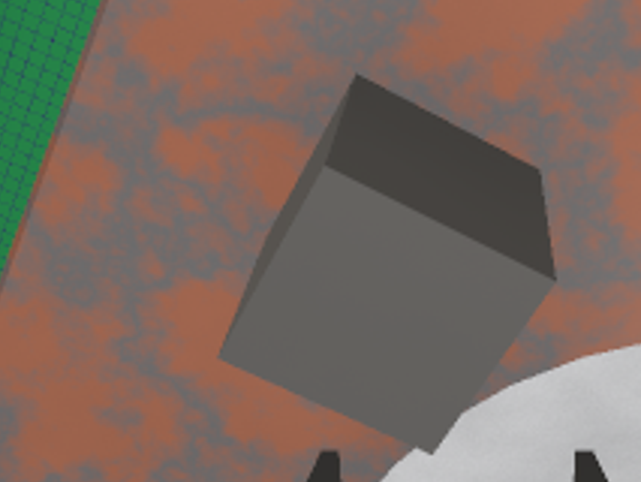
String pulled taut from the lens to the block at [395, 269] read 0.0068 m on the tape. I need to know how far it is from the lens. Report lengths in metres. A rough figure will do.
Roughly 0.17 m. The 0.0068 m figure must have the wrong number or unit.

